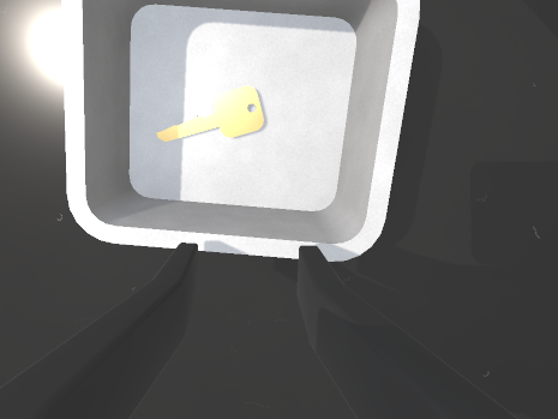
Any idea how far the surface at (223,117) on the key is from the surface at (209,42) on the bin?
0.034 metres.
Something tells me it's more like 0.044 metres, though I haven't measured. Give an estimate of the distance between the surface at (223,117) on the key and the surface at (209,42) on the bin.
0.034 metres.
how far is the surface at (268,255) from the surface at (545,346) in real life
0.178 metres.
